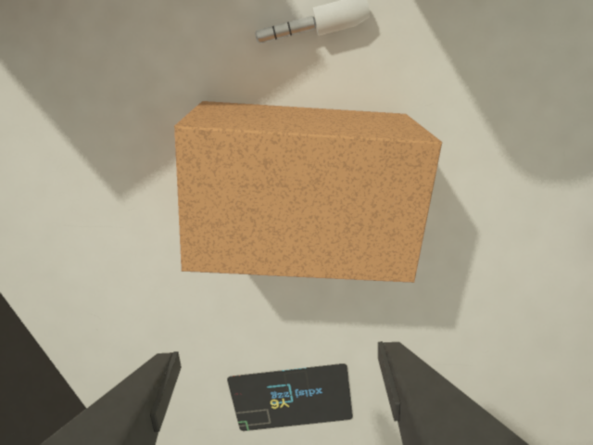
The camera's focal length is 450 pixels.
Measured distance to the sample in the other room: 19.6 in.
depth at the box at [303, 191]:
7.5 in
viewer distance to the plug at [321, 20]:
8.3 in
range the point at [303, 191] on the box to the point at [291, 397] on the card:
7.6 in
